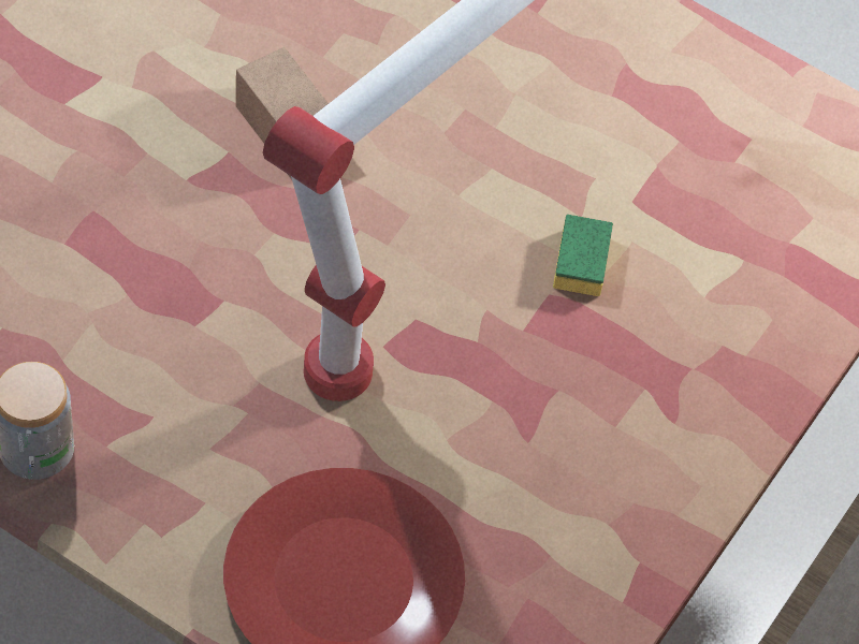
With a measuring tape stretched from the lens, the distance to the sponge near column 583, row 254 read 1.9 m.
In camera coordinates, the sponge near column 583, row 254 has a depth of 1.9 m.
